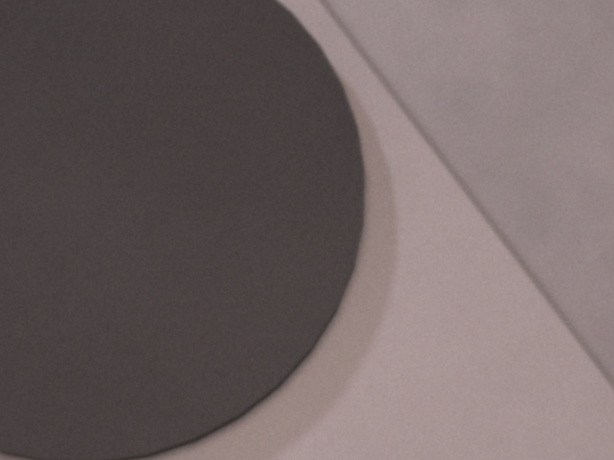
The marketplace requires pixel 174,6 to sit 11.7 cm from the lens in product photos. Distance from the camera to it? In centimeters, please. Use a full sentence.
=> The camera depth at pixel 174,6 is 32.3 centimetres.
